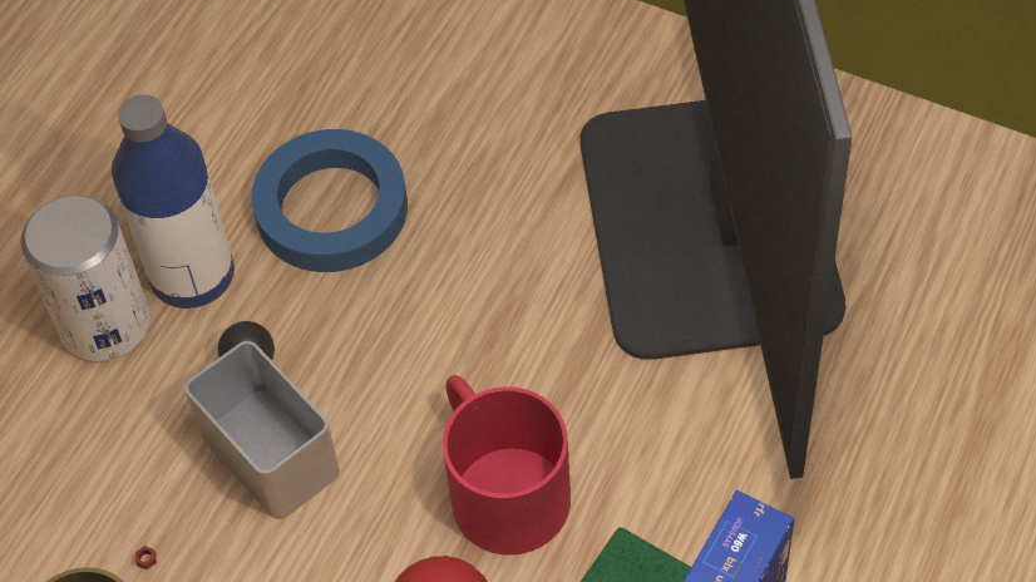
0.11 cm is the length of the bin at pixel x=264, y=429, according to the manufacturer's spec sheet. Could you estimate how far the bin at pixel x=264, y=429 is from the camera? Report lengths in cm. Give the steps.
0.11 cm can't be right, so I'll go by the picture.
Actual span ≈ 11.4 cm
Edges: (208, 366), (319, 490)
Span in the image = √((319 - 208)² + (490 - 366)²) = 166 px
Focal length ≈ 2070 px
Depth = focal length · actual span / span in the image = 2070 · 11.4 / 166 = 142.2 cm
